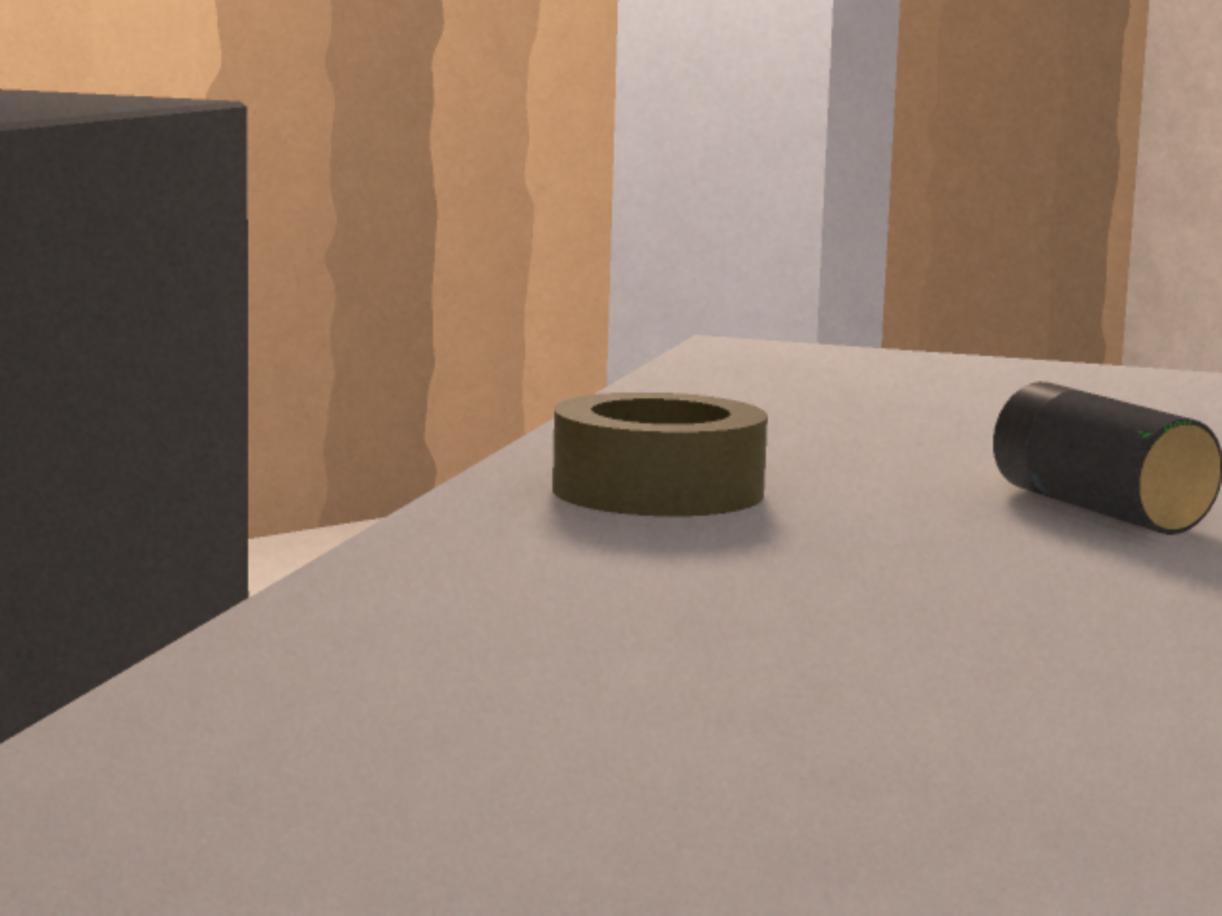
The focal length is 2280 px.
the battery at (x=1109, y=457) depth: 499 mm
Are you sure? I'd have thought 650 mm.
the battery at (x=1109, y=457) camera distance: 499 mm
